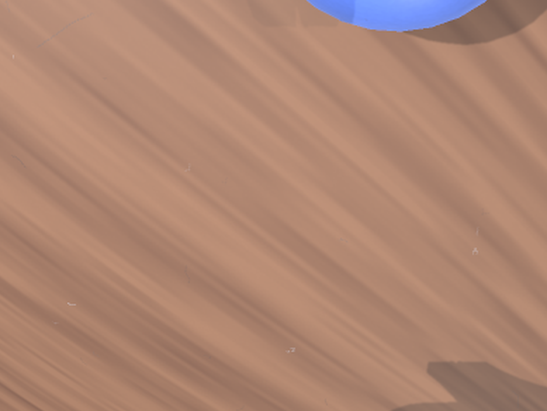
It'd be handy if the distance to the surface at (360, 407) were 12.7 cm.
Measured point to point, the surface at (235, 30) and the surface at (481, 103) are 5.4 cm apart.
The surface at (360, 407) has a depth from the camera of 16.7 cm.
